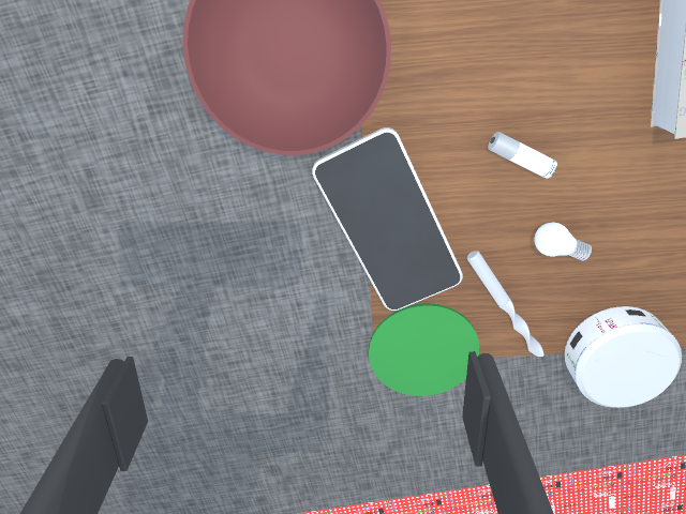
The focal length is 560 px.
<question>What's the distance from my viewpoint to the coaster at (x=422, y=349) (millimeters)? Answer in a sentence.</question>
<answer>The z-distance from the camera to the coaster at (x=422, y=349) is 487 mm.</answer>
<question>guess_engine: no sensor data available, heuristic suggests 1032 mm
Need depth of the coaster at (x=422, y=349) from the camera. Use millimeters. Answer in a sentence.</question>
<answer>The distance from the camera to the coaster at (x=422, y=349) is 487 mm.</answer>
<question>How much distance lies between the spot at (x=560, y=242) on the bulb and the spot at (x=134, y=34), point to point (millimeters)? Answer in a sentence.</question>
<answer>In the real scene, the spot at (x=560, y=242) on the bulb and the spot at (x=134, y=34) are separated by 335 mm, point to point.</answer>
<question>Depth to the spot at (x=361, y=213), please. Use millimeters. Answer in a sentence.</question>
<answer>The distance from the camera to the spot at (x=361, y=213) is 426 mm.</answer>
